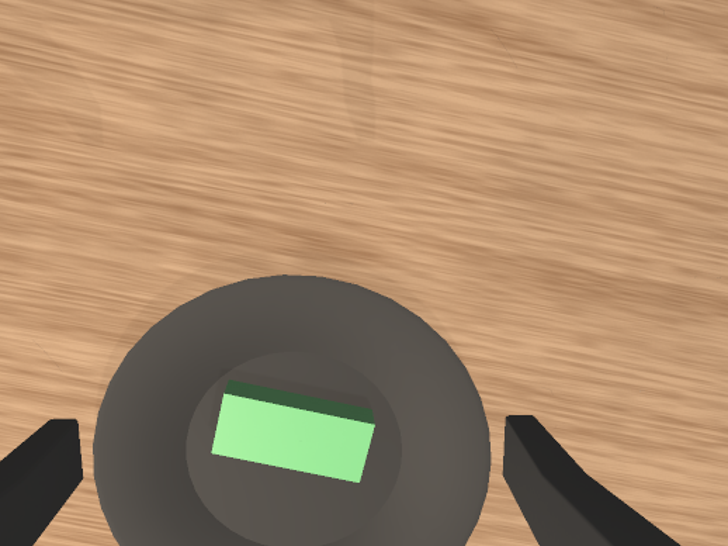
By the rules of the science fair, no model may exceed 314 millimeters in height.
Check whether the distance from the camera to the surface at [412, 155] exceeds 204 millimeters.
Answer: Yes.
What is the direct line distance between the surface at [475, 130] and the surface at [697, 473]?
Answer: 206 millimeters.
